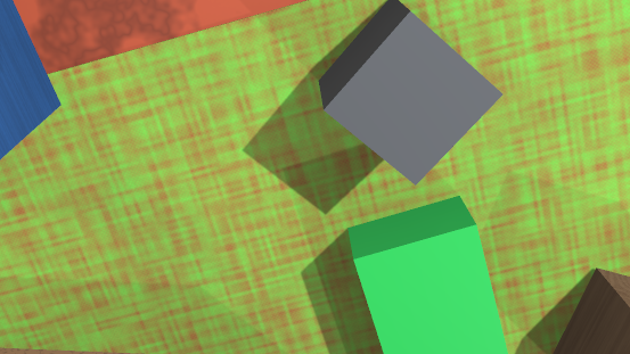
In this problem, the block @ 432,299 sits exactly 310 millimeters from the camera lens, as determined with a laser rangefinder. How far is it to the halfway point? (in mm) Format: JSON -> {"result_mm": 155}
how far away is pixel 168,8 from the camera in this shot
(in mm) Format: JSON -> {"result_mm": 294}
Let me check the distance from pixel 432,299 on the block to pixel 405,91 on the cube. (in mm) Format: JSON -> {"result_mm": 99}
